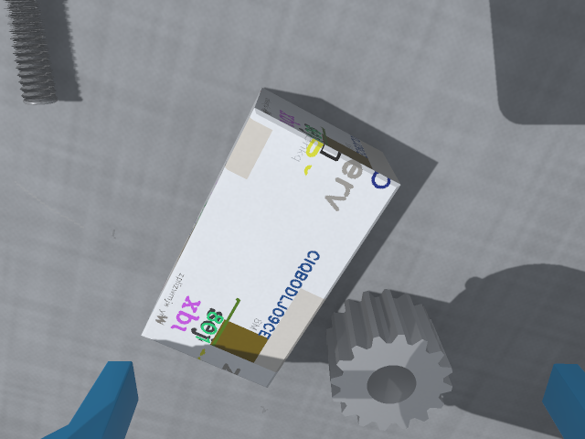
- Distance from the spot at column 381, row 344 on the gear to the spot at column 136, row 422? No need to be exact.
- 0.09 m
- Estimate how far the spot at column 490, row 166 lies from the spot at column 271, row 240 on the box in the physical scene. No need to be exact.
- 0.06 m
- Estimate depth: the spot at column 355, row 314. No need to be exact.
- 0.14 m
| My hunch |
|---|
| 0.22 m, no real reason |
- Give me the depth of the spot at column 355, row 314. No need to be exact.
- 0.14 m
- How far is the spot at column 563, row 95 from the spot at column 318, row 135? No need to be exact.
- 0.07 m
